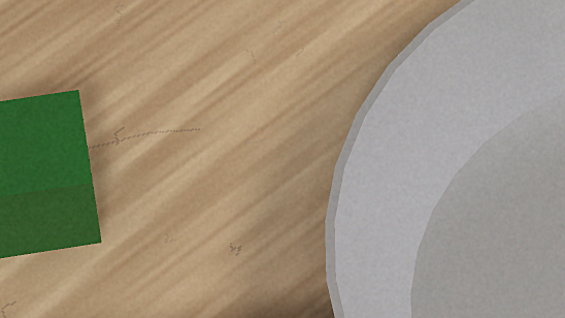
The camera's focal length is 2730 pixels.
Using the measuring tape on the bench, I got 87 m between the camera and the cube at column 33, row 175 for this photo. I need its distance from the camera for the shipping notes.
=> That 87 m doesn't fit this picture. I'd estimate 87 cm.
